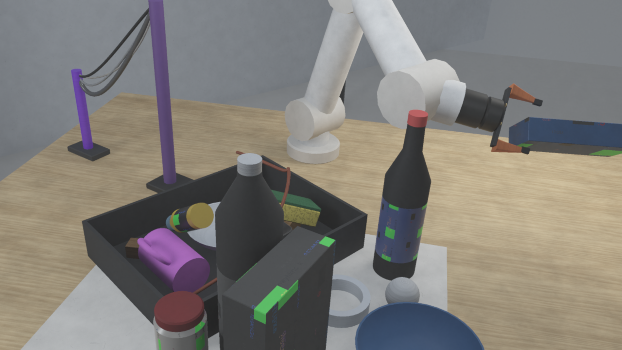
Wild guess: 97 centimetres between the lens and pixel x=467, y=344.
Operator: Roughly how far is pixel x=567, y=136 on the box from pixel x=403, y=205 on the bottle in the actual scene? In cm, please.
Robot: 29 centimetres
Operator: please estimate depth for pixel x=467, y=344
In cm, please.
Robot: 80 centimetres
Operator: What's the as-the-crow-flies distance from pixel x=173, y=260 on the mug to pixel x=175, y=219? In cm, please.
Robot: 11 centimetres
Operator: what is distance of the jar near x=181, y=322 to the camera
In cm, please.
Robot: 64 centimetres
